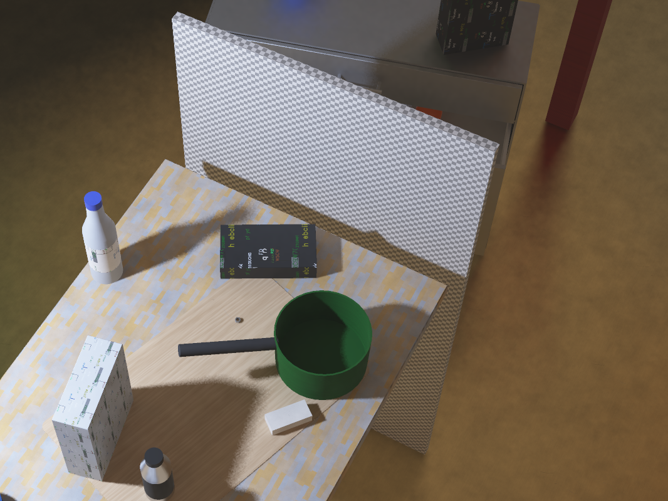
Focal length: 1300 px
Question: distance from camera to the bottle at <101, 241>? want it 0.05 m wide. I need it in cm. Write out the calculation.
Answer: Actual size: about 5.8 cm
Endpoints: (84, 240), (116, 234)
Size in pixels = sqrt((116 - 84)^2 + (240 - 234)^2) = 33 px
Depth = focal length * actual size / size in pixels = 1300 * 5.8 / 33 = 228.5 cm
